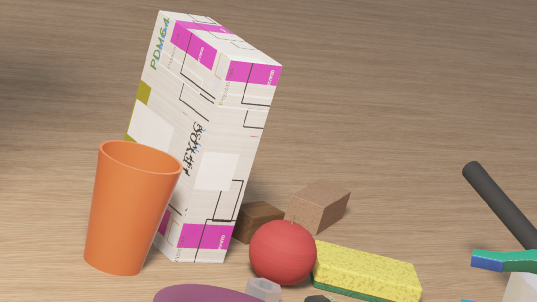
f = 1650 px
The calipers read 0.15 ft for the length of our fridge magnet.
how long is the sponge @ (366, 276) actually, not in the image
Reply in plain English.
The overall length of the sponge @ (366, 276) works out to 0.4 ft.
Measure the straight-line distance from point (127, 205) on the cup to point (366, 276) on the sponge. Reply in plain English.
The 3D distance between point (127, 205) on the cup and point (366, 276) on the sponge comes to 0.9 ft.
